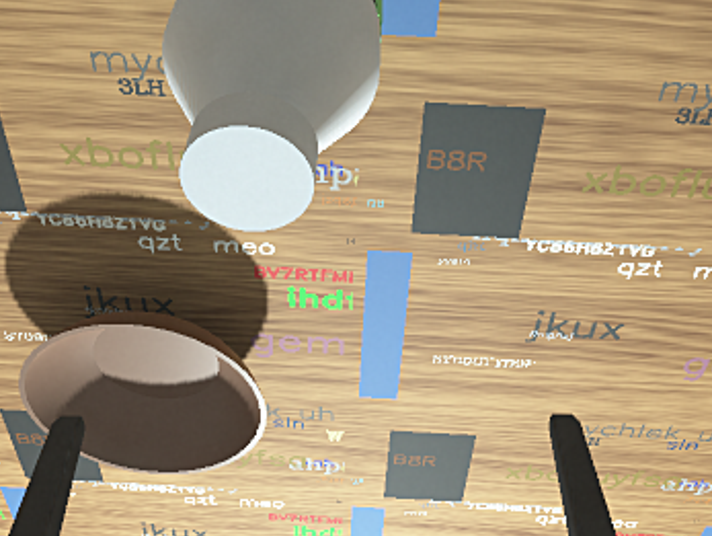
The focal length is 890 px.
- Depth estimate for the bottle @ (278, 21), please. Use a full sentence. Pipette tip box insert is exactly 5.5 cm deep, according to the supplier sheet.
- The camera sees the bottle @ (278, 21) at a depth of 20.5 cm.
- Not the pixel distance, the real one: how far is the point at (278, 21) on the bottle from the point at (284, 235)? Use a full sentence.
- Taking depth into account, the point at (278, 21) on the bottle and the point at (284, 235) are 22 cm apart.
